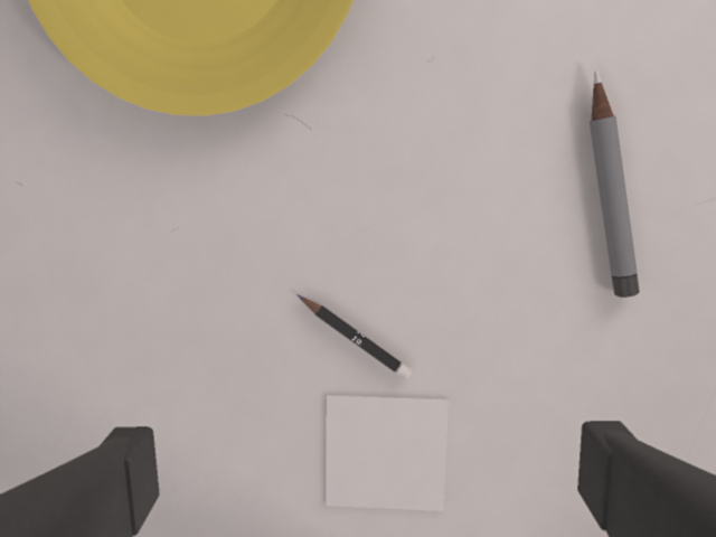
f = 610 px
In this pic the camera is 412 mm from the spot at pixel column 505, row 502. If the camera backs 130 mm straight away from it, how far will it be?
542 mm.
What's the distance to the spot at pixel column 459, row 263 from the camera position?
383 mm.
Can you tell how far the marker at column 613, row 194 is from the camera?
355 mm.
